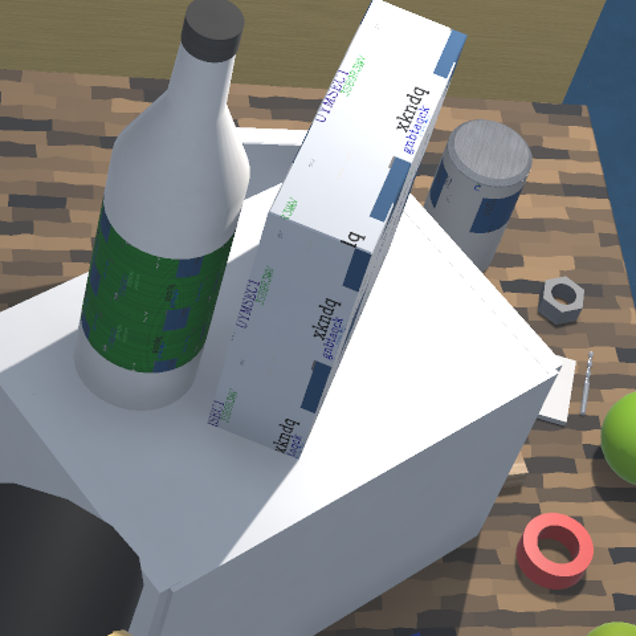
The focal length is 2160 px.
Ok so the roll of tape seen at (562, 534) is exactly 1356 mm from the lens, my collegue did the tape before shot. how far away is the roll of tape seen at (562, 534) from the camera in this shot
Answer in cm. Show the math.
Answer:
Distance from the camera = 135.6 cm (as stated)
So the depth is 135.6 cm.
